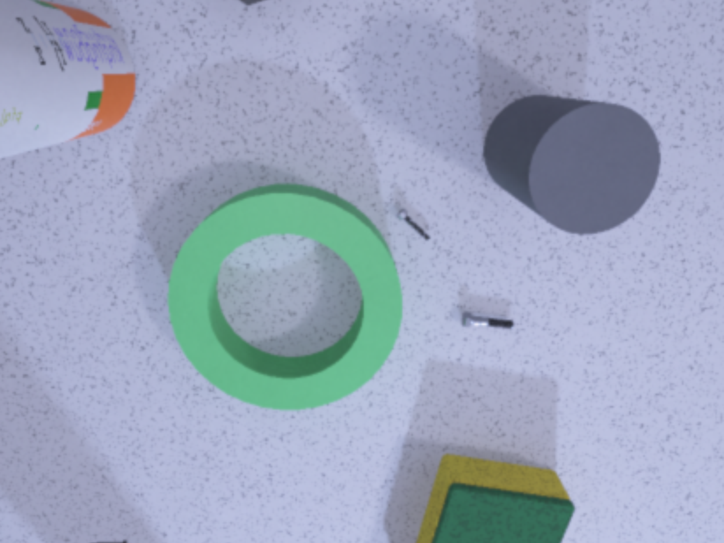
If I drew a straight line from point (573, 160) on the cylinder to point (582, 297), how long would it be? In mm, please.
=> 118 millimeters
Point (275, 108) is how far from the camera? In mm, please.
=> 271 millimeters
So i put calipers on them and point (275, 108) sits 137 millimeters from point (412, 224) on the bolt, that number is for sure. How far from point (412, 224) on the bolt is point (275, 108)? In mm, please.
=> 137 millimeters
